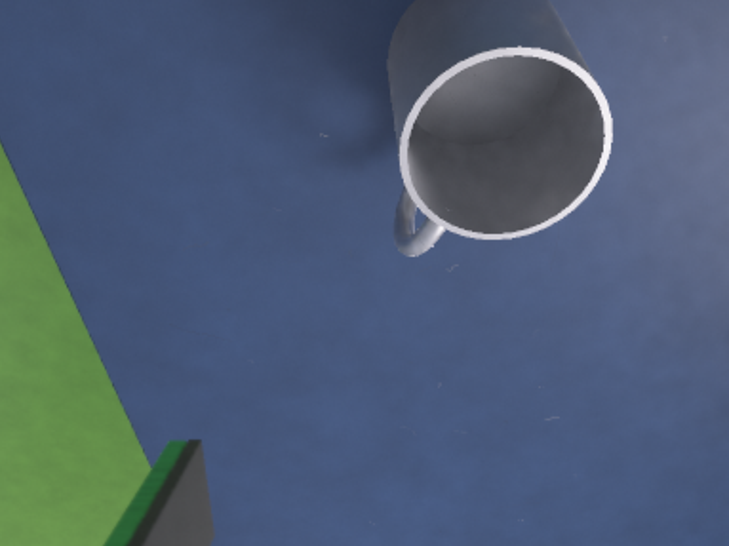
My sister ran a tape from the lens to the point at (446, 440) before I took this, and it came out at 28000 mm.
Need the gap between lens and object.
It looks closer to 533 mm, so I'd double-check that 28000 mm.
